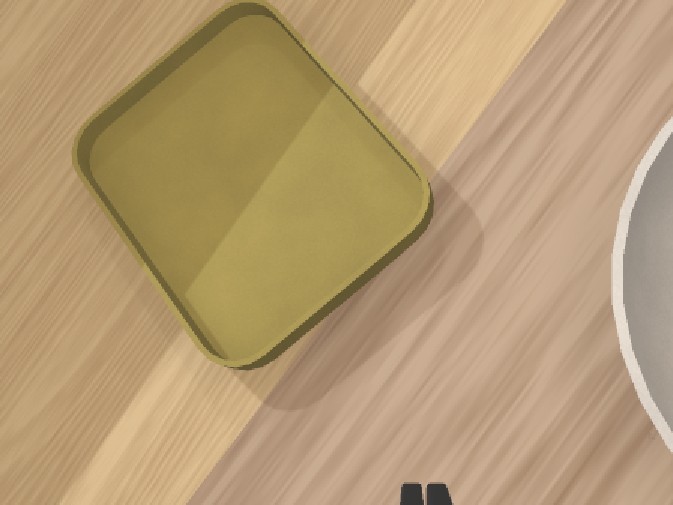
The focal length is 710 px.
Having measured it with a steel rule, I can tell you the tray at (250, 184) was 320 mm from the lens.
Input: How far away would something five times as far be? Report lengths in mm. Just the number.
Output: 1600
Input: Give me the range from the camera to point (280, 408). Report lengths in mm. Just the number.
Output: 293
